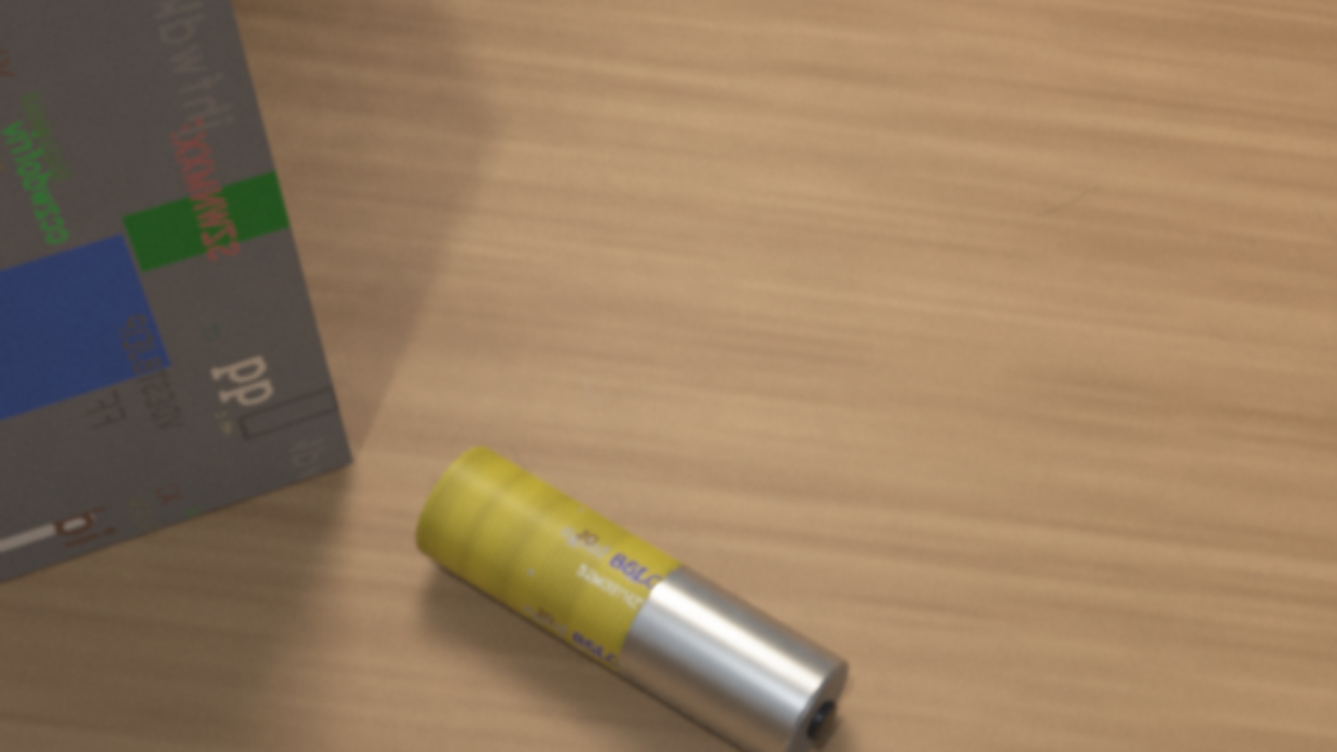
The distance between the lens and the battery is 26.2 centimeters.
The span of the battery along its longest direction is 5.2 centimeters.
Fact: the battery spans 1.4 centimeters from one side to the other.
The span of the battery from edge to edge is 1.4 centimeters.
